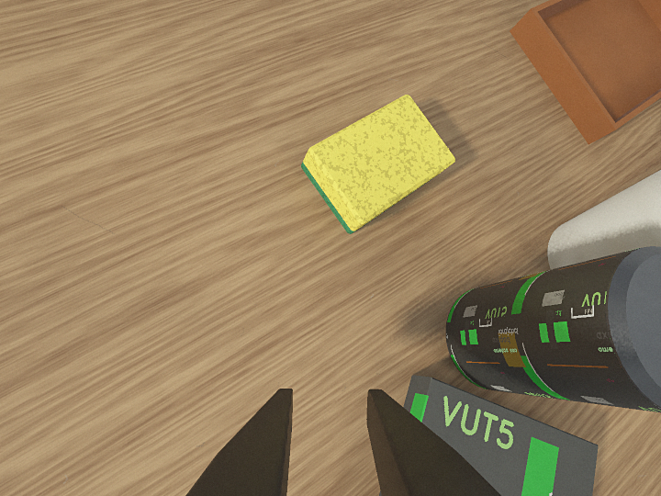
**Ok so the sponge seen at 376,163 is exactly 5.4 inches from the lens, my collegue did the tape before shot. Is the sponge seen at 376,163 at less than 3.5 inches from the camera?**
No.

